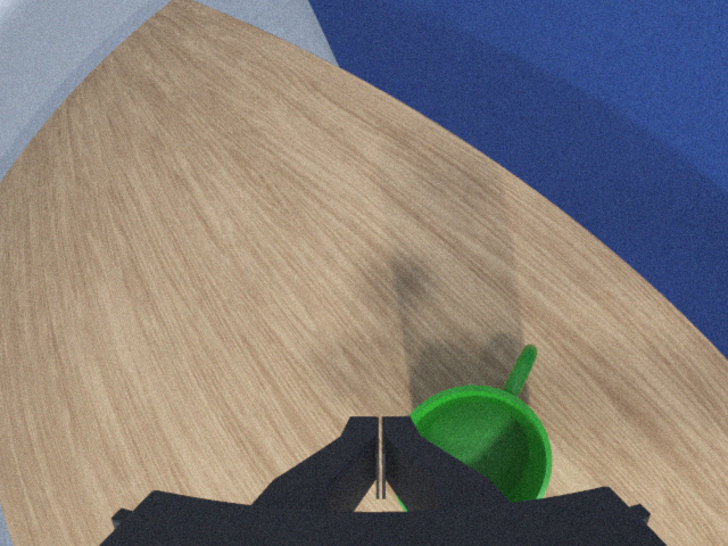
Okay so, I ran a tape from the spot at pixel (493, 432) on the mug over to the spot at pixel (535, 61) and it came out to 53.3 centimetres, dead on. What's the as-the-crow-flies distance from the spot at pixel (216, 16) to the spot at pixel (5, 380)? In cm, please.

64.7 centimetres.

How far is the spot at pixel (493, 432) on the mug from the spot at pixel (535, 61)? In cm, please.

53.3 centimetres.

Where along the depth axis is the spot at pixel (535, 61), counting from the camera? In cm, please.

50.5 centimetres.

